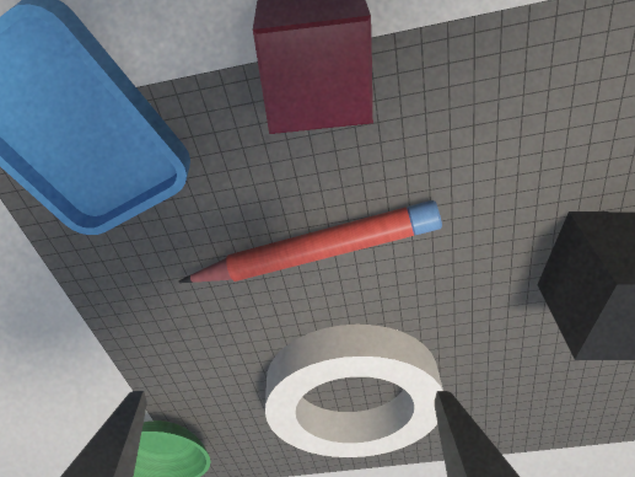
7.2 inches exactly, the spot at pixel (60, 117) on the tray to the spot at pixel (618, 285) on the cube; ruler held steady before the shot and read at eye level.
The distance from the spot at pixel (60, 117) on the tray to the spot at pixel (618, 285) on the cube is 7.2 inches.
